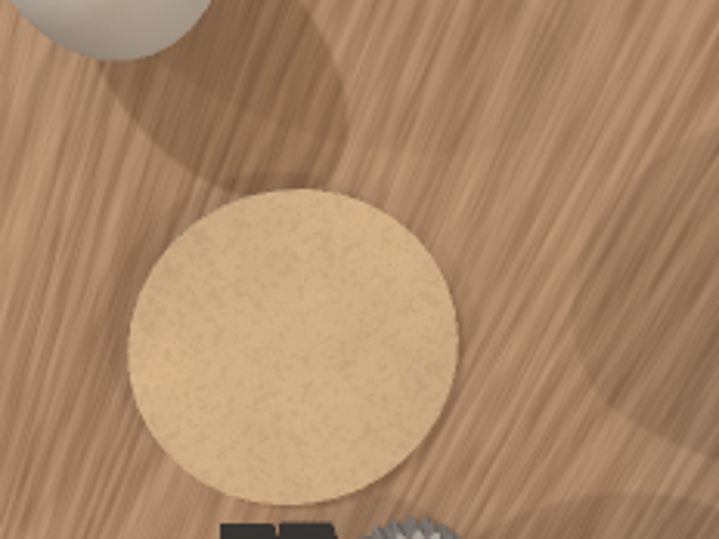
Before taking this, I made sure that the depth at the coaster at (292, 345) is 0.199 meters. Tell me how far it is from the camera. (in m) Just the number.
0.199

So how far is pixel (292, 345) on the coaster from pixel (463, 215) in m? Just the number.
0.06

